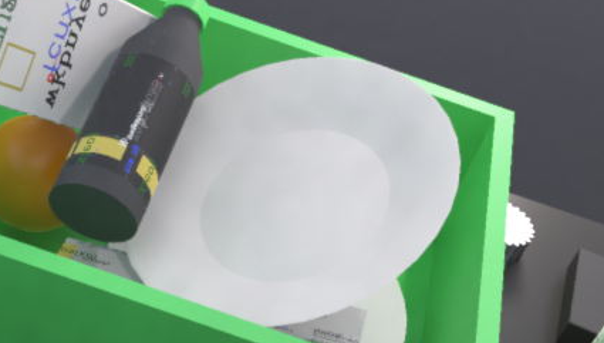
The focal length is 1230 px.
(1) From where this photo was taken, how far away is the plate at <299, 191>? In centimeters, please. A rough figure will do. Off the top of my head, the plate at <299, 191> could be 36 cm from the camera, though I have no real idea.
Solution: approximately 78 cm
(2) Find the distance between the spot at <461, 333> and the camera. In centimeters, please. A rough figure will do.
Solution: approximately 76 cm
